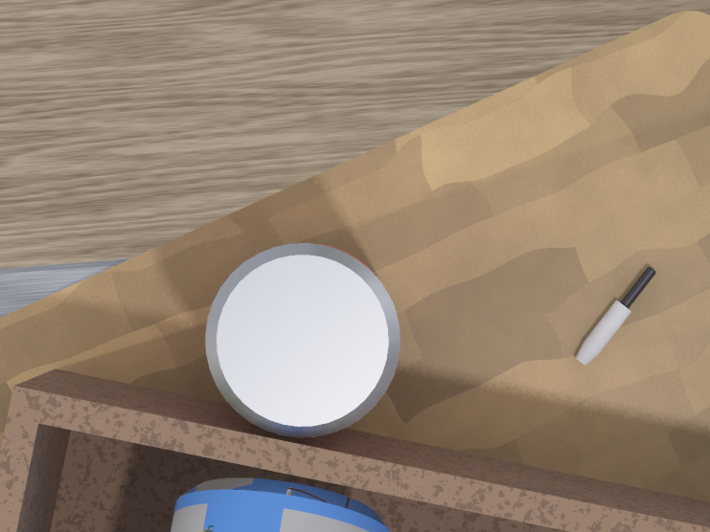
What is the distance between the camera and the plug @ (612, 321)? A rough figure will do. 98 cm.
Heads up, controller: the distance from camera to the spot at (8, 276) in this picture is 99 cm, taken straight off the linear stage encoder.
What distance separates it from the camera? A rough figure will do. According to the information above, 99 cm.
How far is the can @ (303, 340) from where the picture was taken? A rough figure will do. That's 87 cm.
